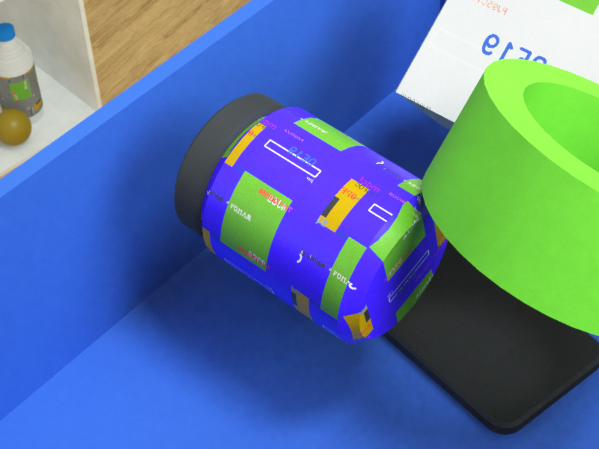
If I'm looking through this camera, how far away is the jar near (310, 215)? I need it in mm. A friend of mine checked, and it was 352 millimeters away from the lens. 352mm
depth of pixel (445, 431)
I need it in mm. ~409mm
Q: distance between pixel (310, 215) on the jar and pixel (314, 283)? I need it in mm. ~19mm
